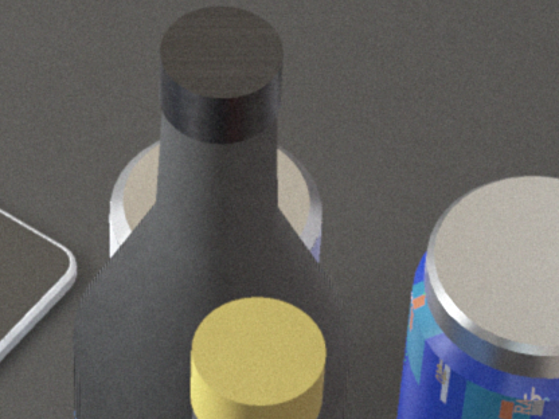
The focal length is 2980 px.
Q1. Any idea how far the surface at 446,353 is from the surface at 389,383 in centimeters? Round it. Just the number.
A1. 16

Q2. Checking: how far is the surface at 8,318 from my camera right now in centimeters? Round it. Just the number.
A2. 103

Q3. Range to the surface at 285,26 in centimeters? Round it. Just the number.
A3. 114

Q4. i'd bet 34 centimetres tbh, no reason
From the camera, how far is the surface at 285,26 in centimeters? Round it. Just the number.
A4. 114

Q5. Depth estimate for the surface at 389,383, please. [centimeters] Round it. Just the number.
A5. 103

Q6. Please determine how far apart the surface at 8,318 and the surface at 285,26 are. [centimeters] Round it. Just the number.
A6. 18

